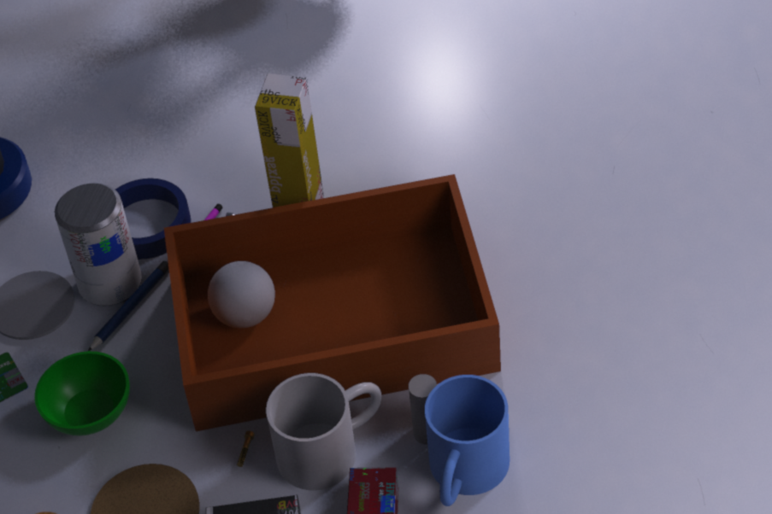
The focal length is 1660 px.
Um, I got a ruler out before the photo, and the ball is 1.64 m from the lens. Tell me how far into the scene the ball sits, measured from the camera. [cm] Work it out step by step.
Distance from the camera = 164.0 cm (given)
So the depth is 164.0 cm.
